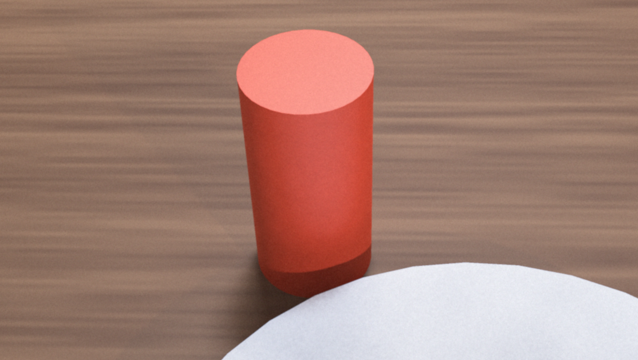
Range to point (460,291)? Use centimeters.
23.1 cm
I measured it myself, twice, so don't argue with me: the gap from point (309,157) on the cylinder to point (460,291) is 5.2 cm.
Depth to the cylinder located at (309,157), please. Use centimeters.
21.4 cm
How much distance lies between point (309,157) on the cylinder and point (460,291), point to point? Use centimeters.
5.2 cm
